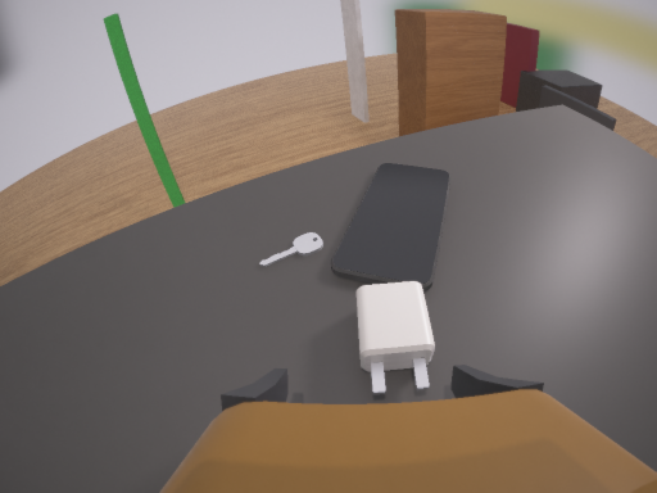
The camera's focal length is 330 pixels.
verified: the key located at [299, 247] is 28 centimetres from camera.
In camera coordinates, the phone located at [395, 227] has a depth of 27.5 centimetres.
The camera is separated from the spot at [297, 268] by 26.6 centimetres.
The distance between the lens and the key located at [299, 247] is 28 centimetres.
